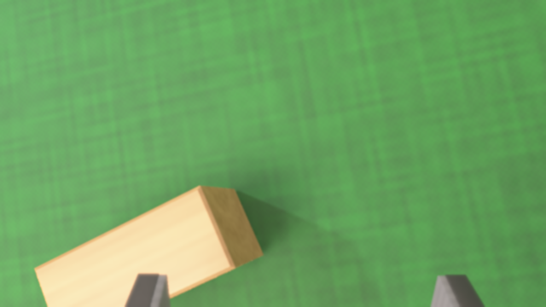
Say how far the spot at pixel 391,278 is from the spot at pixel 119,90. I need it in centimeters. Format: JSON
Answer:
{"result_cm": 13.8}
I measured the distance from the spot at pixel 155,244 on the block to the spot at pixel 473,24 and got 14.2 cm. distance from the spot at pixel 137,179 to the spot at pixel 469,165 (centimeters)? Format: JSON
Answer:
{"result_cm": 13.4}
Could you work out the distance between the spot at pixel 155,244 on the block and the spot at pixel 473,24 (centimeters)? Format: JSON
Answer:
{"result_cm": 14.2}
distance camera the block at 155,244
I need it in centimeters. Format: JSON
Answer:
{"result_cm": 16.2}
